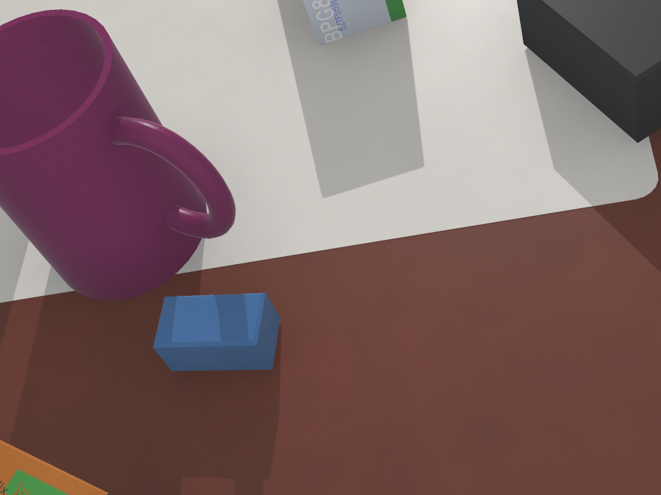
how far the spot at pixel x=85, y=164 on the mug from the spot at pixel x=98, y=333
3.4 inches
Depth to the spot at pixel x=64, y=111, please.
17.1 inches
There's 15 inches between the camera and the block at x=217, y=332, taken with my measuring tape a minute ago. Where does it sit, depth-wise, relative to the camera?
15 inches
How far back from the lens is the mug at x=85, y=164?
14.4 inches
